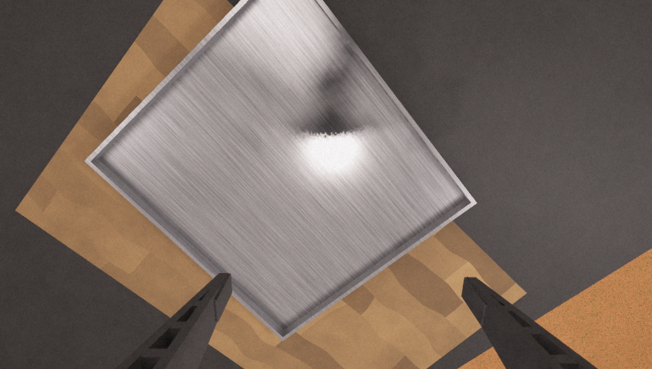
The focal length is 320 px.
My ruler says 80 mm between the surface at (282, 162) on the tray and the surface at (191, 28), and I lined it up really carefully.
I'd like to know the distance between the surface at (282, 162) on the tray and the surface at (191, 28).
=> 80 mm
